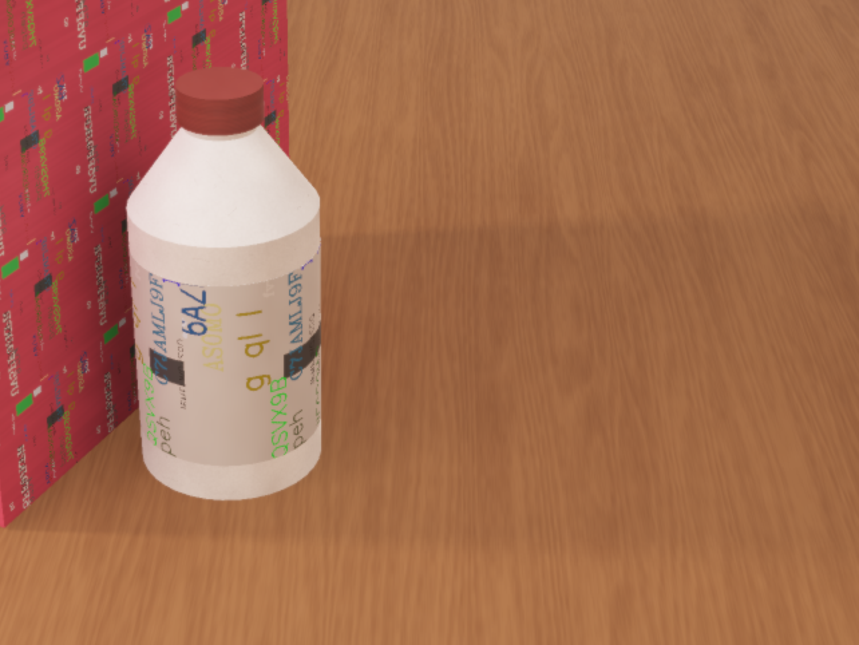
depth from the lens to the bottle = 565 mm
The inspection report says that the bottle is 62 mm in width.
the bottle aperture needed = 62 mm
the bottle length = 146 mm
